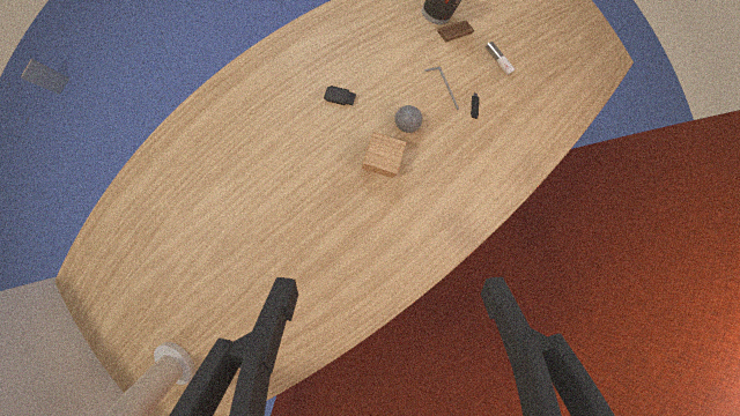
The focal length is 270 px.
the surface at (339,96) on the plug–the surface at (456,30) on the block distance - 0.26 metres
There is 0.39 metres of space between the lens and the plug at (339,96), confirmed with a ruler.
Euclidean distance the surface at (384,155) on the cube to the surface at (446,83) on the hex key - 0.189 metres
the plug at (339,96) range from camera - 0.39 metres
